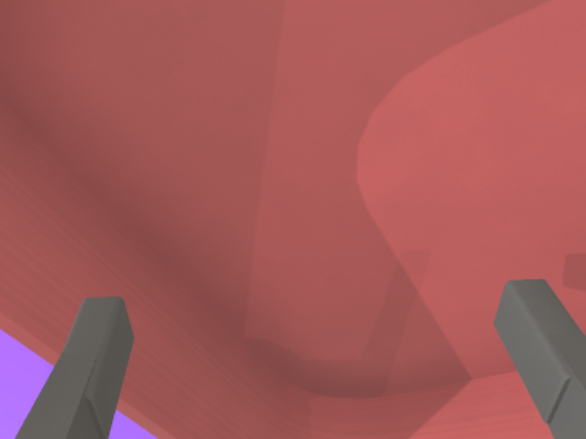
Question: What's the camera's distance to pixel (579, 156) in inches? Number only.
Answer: 6.4

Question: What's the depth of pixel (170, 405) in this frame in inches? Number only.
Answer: 7.4

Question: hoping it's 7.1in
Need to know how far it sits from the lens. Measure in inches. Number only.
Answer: 7.4

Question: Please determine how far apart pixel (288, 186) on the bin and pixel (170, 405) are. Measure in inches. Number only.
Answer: 3.6

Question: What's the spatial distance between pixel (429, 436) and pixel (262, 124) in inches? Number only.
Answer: 6.7

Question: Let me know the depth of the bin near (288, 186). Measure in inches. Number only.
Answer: 7.1

